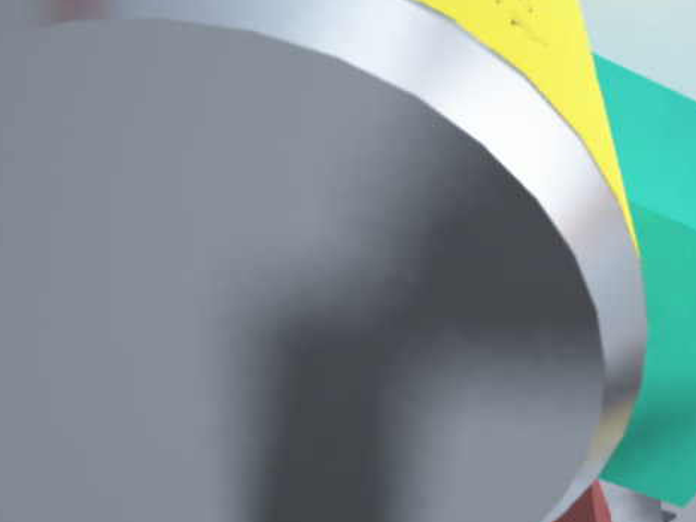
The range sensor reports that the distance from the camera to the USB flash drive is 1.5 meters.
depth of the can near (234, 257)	0.071 meters
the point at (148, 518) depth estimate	0.091 meters
